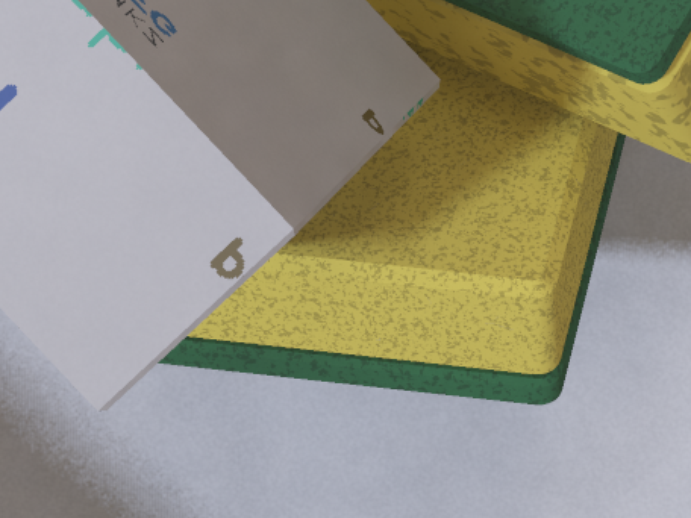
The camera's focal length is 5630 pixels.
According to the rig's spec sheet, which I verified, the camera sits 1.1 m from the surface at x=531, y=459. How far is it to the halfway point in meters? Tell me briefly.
That would be 0.55 m.
